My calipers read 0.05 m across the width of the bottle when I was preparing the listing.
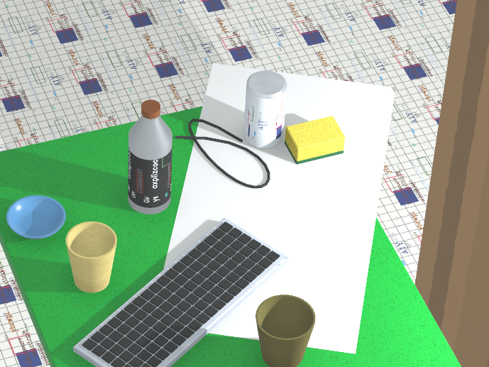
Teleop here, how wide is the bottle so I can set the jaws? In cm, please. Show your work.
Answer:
True size = 5.0 cm (your figure)
There's nothing to calculate: the width is 5.0 cm.
